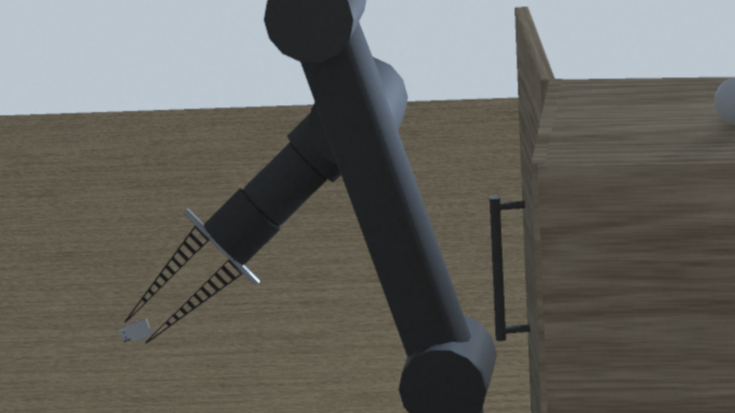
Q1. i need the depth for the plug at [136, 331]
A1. Approx. 11.8 ft.

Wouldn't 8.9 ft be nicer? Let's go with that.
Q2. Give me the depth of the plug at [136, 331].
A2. Approx. 11.8 ft.

